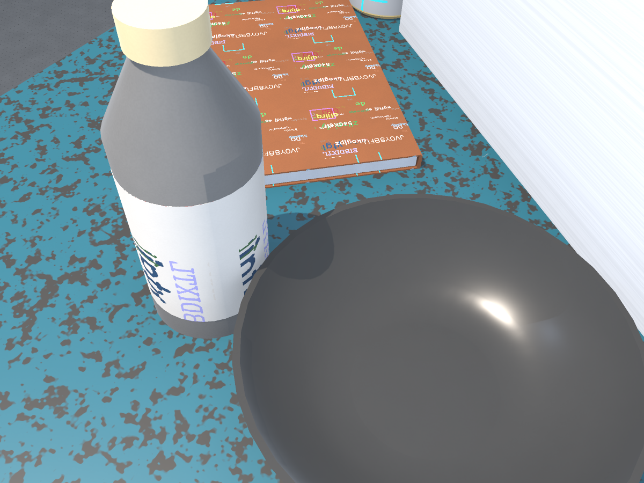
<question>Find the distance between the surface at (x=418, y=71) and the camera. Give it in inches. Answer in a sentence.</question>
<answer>The z-distance from the camera to the surface at (x=418, y=71) is 17.3in.</answer>
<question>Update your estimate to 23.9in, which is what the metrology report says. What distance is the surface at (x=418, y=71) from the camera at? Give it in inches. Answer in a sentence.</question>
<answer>Seen from the camera, the surface at (x=418, y=71) lies at a depth of 23.9in.</answer>
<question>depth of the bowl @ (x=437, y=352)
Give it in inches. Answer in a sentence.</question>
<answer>Along the camera's viewing axis, the bowl @ (x=437, y=352) is 15.5in out.</answer>
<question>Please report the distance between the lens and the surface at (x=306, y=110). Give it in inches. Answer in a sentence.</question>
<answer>The range from the camera to the surface at (x=306, y=110) is 21.1in.</answer>
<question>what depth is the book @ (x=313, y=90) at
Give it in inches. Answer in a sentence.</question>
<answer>Along the camera's viewing axis, the book @ (x=313, y=90) is 21.9in out.</answer>
